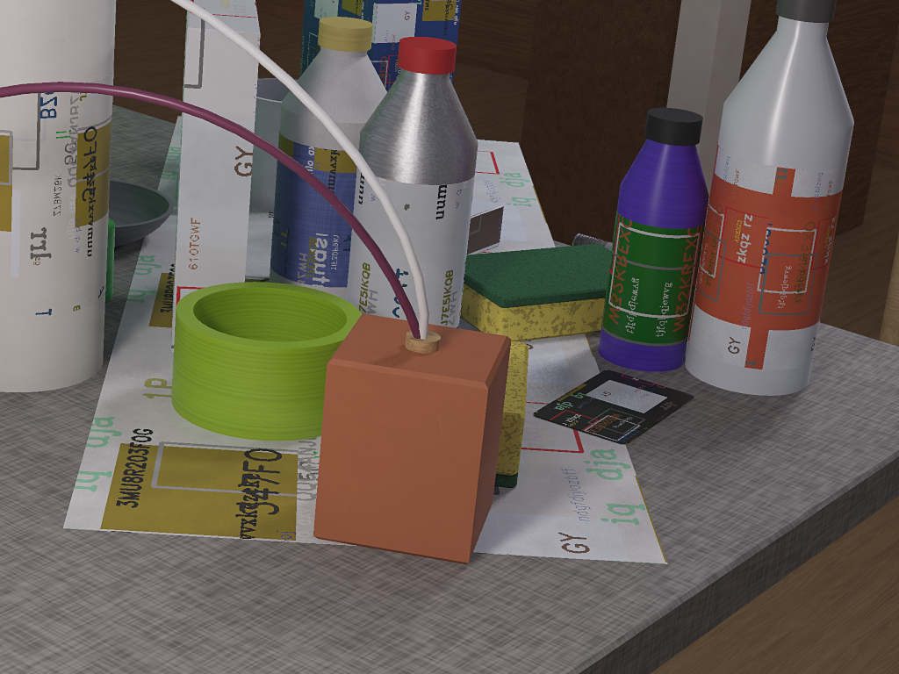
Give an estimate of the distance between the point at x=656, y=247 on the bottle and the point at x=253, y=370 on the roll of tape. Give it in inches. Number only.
9.7

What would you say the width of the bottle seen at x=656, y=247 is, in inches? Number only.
1.9

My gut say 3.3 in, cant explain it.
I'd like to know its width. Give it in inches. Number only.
1.9

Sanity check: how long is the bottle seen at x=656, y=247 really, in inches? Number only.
5.7

